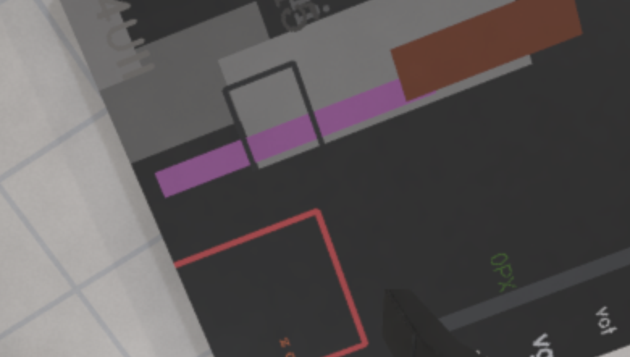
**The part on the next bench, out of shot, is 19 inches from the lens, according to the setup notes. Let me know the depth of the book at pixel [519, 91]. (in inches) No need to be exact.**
7

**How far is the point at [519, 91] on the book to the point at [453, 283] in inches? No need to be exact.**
2

